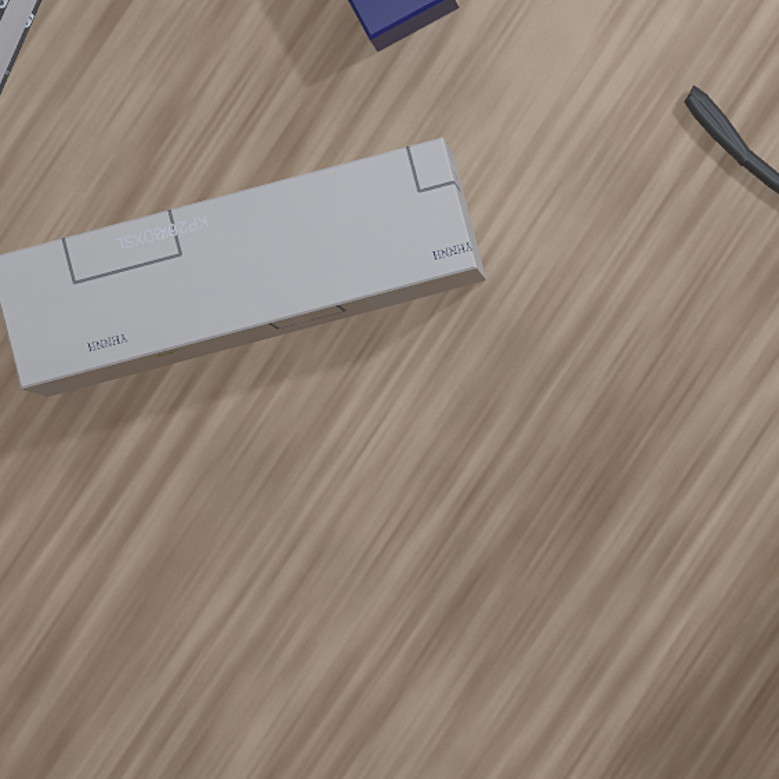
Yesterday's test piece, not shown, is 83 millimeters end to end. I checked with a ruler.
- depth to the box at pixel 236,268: 918 millimeters
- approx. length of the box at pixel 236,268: 174 millimeters
